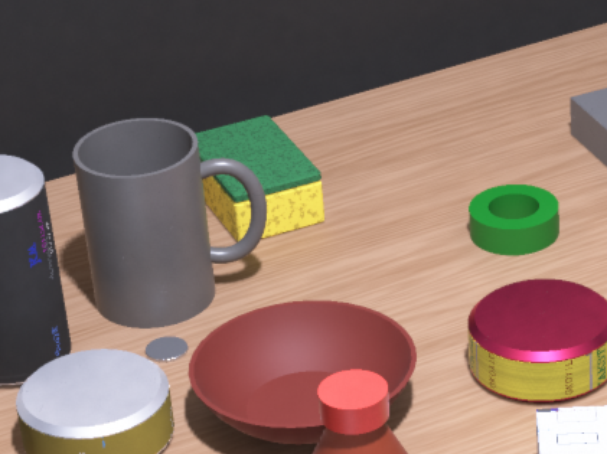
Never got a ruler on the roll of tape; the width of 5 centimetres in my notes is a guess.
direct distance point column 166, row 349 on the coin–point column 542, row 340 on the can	23 centimetres
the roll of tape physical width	6 centimetres
